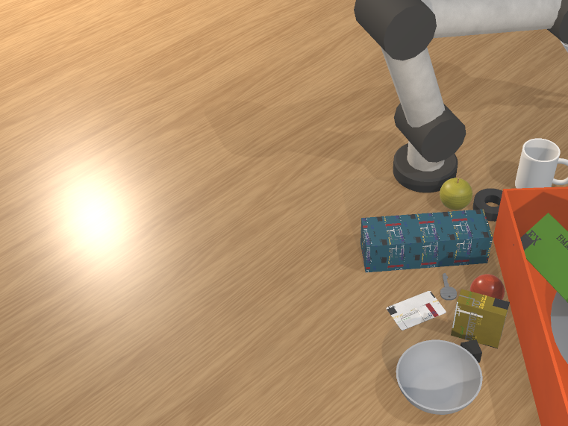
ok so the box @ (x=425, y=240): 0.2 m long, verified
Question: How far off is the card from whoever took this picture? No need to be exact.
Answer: The depth of the card is 1.2 m.

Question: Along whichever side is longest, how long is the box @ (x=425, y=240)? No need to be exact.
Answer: The span of the box @ (x=425, y=240) along its longest direction is 0.2 m.

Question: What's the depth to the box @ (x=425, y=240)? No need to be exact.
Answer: The z-distance from the camera to the box @ (x=425, y=240) is 1.2 m.

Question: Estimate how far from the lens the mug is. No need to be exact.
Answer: The camera is separated from the mug by 1.3 m.

